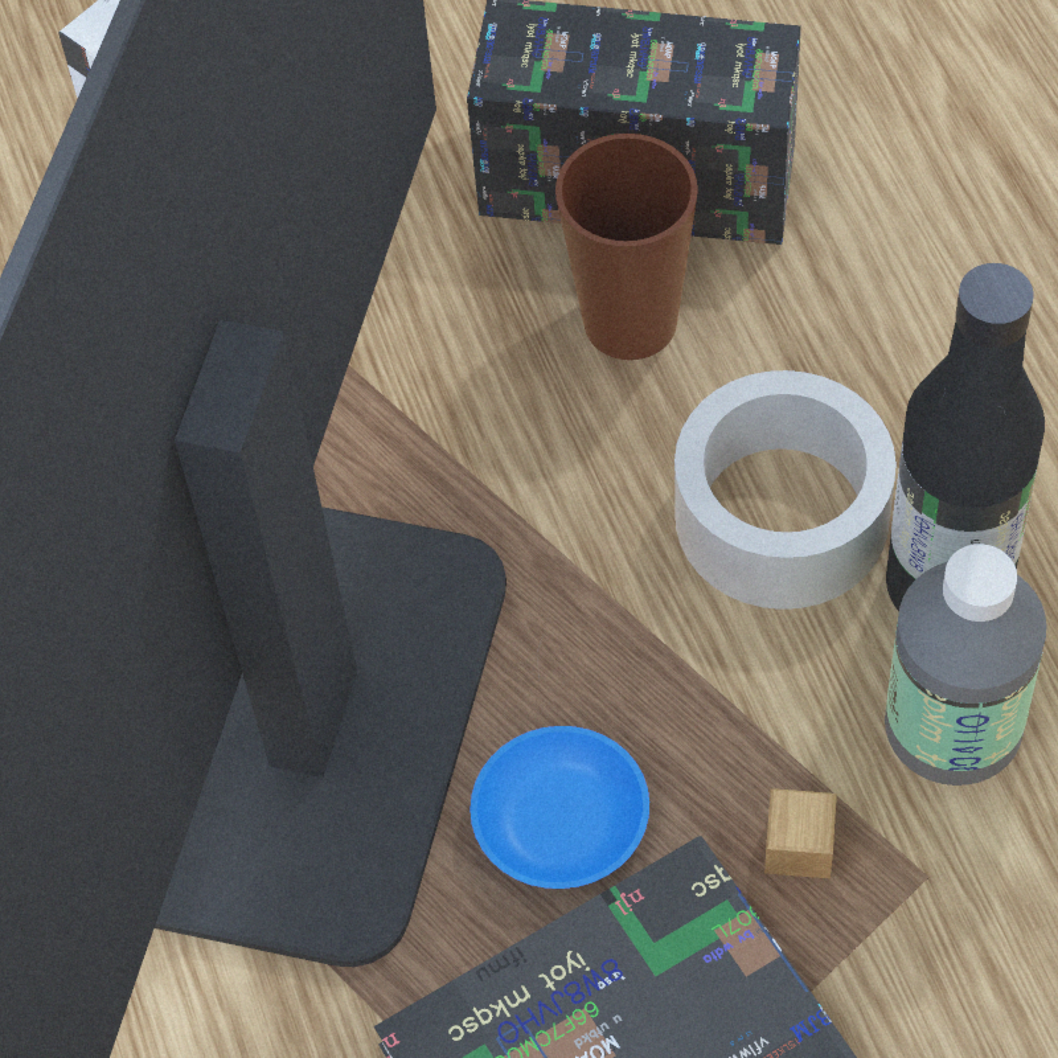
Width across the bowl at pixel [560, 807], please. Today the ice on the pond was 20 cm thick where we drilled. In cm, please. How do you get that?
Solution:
Depth: about 122.9 cm
Edges: (471, 807), (648, 807)
Apparent size = 648 - 471 = 177 px
Focal length: about 2770 px
Real size = depth * apparent size / focal length = 122.9 * 177 / 2770 = 7.9 cm
